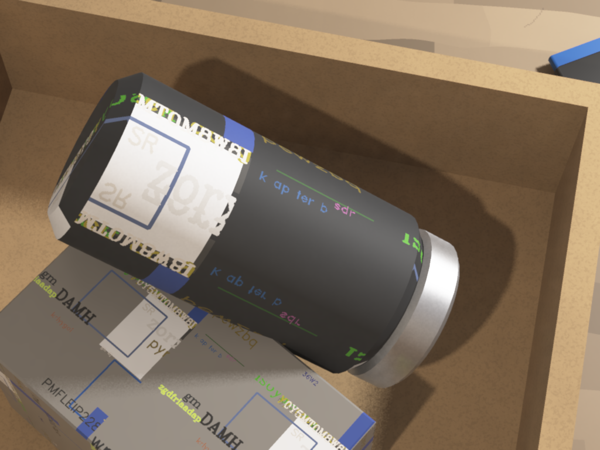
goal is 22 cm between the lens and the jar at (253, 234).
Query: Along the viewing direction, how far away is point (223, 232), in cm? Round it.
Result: 45 cm
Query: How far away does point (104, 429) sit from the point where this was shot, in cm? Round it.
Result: 47 cm
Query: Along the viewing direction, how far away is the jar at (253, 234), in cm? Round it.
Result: 46 cm
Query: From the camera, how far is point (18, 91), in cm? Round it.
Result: 61 cm
